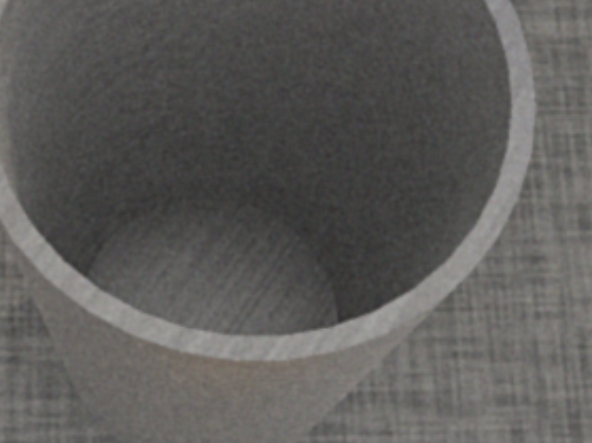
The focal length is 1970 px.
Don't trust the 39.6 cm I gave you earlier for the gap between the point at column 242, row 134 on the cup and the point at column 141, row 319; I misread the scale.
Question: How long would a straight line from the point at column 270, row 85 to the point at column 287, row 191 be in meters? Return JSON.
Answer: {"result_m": 0.031}

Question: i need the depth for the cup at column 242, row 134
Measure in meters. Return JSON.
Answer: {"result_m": 0.324}

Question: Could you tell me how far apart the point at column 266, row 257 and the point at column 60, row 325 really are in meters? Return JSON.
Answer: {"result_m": 0.082}

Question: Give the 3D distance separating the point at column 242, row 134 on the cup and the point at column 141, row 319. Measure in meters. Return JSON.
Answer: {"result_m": 0.093}

